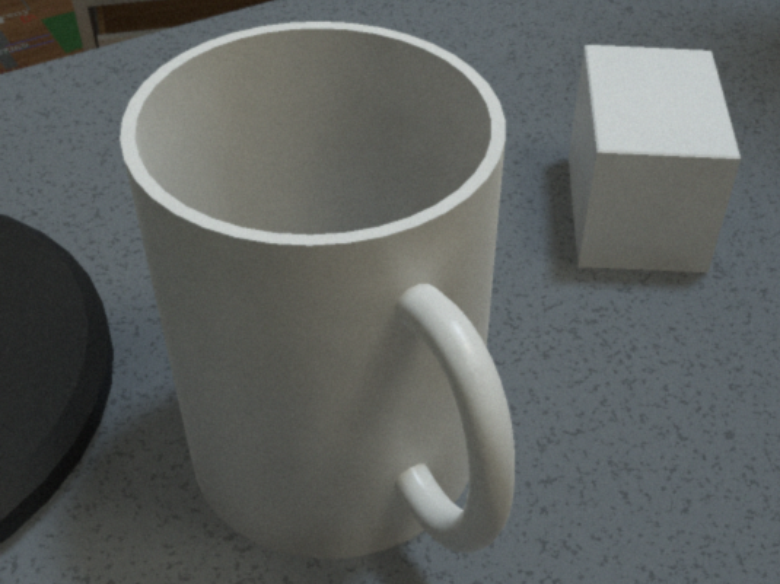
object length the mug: 13.7 centimetres
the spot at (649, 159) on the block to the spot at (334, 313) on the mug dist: 15.4 centimetres
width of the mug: 7.7 centimetres
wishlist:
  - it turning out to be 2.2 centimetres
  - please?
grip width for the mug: 7.7 centimetres
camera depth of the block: 33.9 centimetres
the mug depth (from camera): 22.1 centimetres
